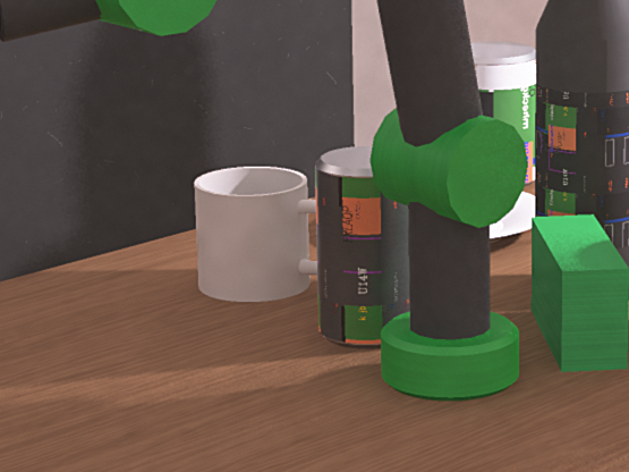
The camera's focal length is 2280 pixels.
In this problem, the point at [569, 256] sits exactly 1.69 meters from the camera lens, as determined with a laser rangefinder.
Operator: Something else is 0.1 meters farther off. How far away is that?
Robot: 1.79 meters
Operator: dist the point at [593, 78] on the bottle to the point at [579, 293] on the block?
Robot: roughly 0.2 meters
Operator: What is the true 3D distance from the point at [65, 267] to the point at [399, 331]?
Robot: roughly 0.42 meters
